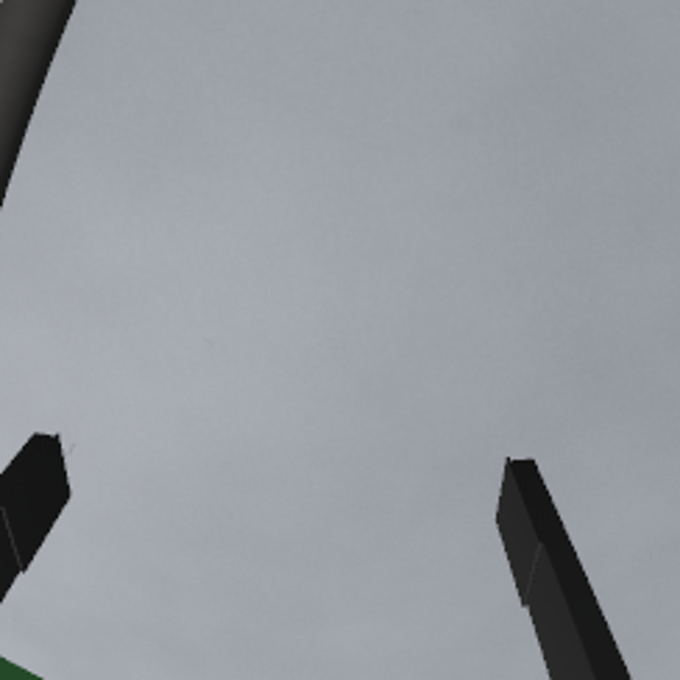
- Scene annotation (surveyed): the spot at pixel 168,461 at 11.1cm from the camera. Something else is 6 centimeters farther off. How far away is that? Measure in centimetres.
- 17.1 centimeters
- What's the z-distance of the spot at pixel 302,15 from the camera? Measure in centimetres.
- Around 7.8 centimeters
